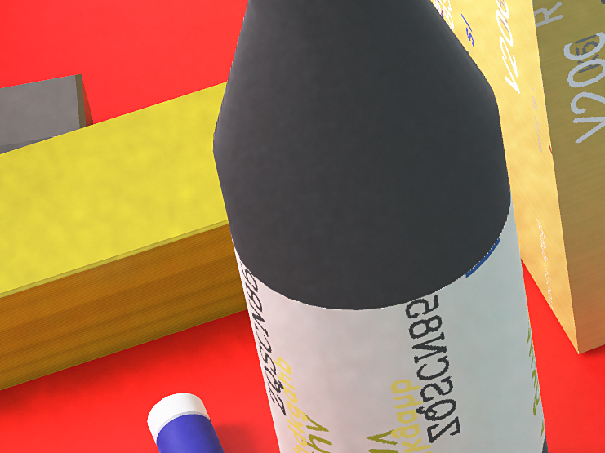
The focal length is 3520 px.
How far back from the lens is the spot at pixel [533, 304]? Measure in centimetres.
87.8 cm, roughly.
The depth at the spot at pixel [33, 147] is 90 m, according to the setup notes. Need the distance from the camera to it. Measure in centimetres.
90 m can't be right. It looks like about 89.8 cm.
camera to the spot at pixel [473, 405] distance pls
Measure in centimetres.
The depth is 75.4 cm.
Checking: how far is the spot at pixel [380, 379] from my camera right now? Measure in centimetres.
Maybe 74 cm.
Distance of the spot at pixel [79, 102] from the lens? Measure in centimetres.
Roughly 92.8 cm.
